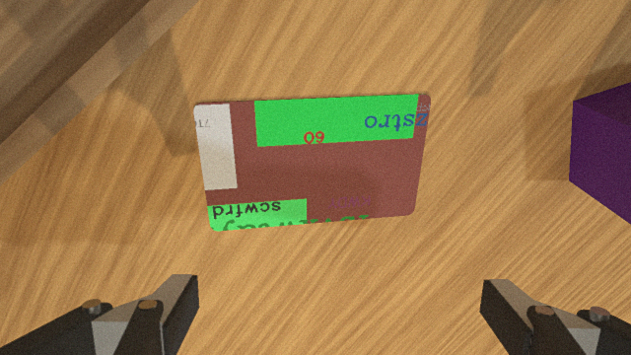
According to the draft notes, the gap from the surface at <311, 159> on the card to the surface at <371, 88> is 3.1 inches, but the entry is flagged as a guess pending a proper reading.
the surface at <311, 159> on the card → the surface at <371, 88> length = 1.4 inches
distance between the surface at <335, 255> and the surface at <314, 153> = 2.1 inches
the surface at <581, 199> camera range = 7.4 inches
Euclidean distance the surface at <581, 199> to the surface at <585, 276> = 2.1 inches
